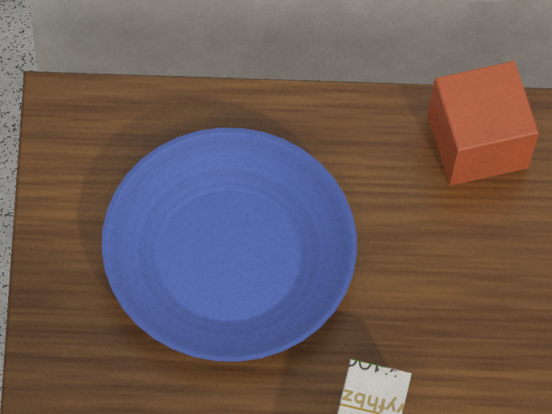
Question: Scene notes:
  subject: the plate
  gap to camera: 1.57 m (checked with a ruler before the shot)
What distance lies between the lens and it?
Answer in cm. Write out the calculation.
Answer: Depth = 157.0 cm (given)
No estimate is needed, so the answer is 157.0 cm.
